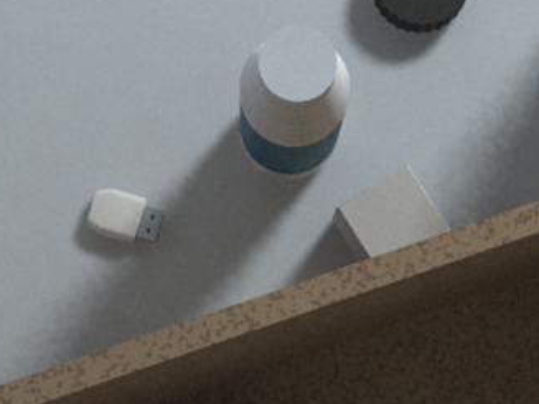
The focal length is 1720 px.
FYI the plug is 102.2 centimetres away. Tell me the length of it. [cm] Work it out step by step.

Depth = 102.2 cm (from the question)
Edge pixels: (93, 207), (159, 227)
Span in the image = sqrt((159 - 93)**2 + (227 - 207)**2) = 69 px
Real span = depth * span in the image / focal length = 102.2 * 69 / 1720 = 4.1 cm
